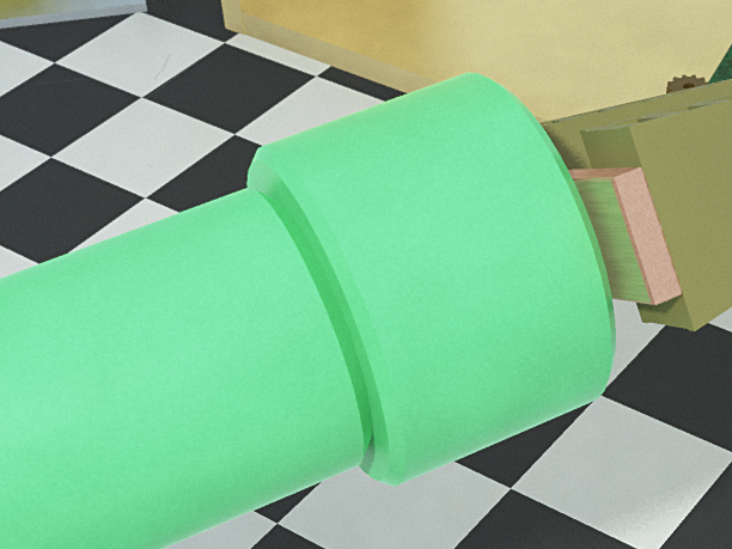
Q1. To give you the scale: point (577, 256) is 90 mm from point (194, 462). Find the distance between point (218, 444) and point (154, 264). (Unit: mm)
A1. 39

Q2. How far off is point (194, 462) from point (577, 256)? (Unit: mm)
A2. 90

